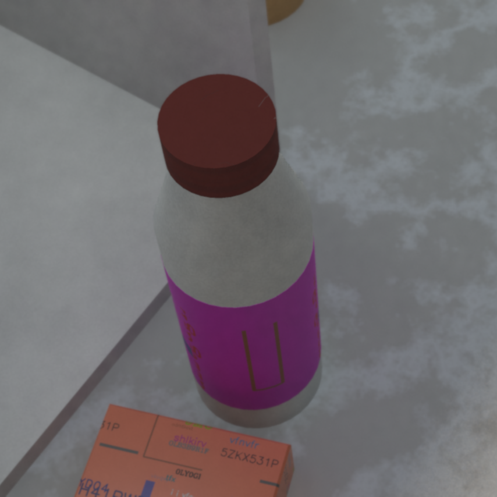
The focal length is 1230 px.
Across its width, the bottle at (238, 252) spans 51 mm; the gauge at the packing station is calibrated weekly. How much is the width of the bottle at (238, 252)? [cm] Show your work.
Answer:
True span = 5.1 cm (as stated)
So the width is 5.1 cm.
